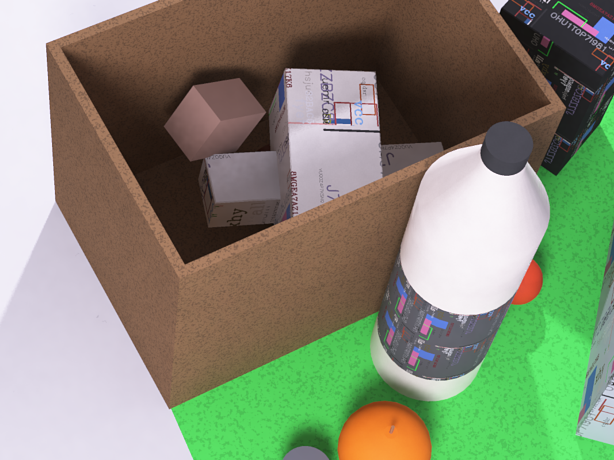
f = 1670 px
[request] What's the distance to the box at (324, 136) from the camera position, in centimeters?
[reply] 122
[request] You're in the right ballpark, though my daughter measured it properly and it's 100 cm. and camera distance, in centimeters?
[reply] 100
